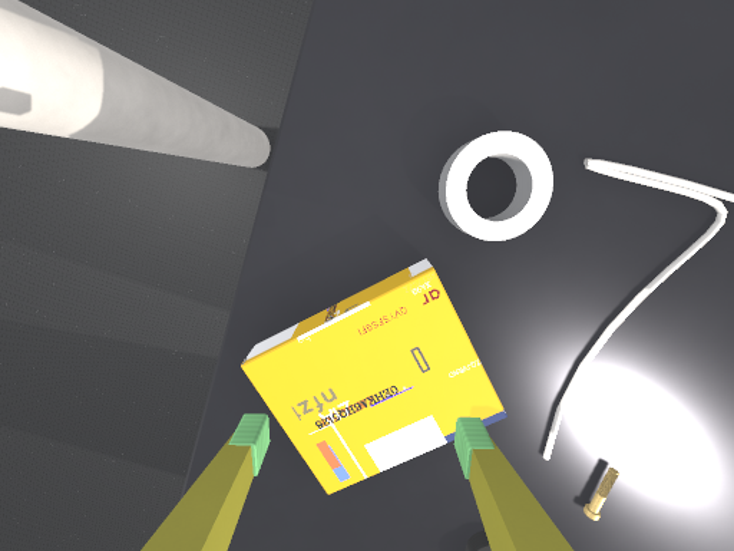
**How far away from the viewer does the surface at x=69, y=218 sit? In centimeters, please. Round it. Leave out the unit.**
83

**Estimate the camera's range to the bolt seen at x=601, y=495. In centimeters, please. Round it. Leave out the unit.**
23

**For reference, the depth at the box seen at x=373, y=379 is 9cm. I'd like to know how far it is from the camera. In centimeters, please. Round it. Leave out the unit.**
9

